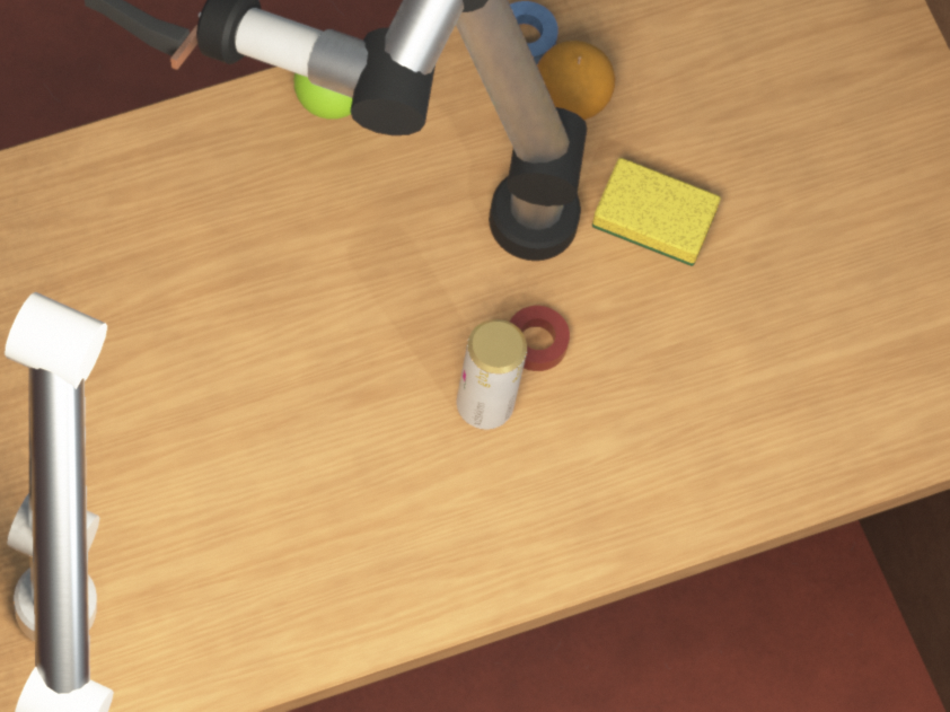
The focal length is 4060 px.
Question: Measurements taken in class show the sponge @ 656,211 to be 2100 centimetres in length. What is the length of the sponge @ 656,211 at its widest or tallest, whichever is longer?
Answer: Roughly 10 centimetres. The 2100 centimetres figure must have the wrong number or unit.

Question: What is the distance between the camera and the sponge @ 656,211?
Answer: 379 centimetres

